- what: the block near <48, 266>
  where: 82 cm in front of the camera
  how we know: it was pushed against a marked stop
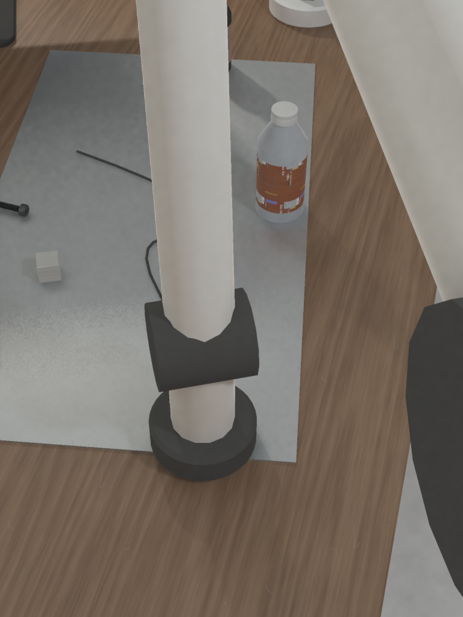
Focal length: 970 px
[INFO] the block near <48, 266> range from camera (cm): 82
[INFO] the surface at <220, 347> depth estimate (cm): 61.4
